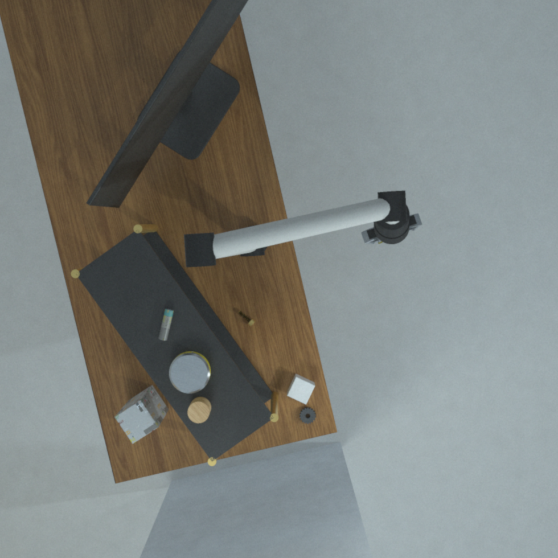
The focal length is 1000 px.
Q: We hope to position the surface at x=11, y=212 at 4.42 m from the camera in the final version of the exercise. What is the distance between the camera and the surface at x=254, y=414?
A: Approximately 2.11 m.
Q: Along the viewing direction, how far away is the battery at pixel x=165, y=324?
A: It's 2.08 m away.
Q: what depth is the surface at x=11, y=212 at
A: That's 3.21 m.
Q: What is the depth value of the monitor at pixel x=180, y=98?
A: Roughly 2.15 m.
